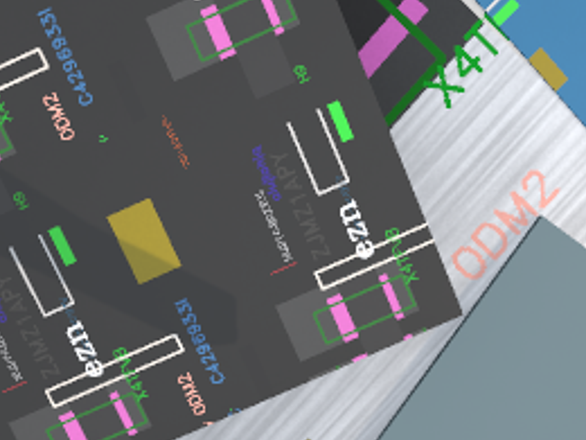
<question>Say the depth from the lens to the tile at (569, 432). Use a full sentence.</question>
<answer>The distance between the lens and the tile at (569, 432) is 19.1 cm.</answer>
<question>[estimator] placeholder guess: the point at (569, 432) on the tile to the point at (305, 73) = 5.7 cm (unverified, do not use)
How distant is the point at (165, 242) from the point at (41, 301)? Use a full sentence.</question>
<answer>The distance from the point at (41, 301) to the point at (165, 242) is 2.9 cm.</answer>
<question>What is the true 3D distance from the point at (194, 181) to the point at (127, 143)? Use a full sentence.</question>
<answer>The segment joining the point at (194, 181) and the point at (127, 143) has a length of 1.5 cm.</answer>
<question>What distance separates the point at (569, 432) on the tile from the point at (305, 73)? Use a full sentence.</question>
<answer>The distance from the point at (569, 432) on the tile to the point at (305, 73) is 10.3 cm.</answer>
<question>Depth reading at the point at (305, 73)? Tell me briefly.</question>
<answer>The depth of the point at (305, 73) is 17.2 cm.</answer>
